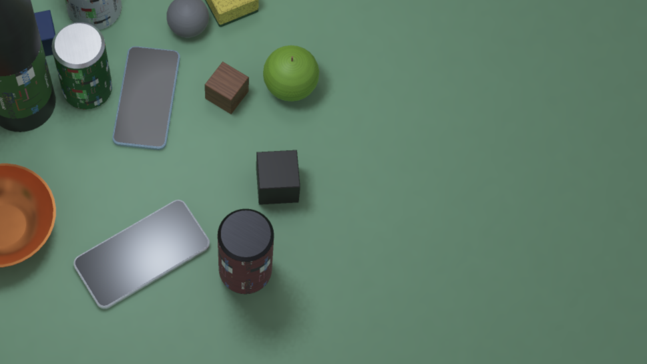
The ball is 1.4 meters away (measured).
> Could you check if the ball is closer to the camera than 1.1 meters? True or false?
False
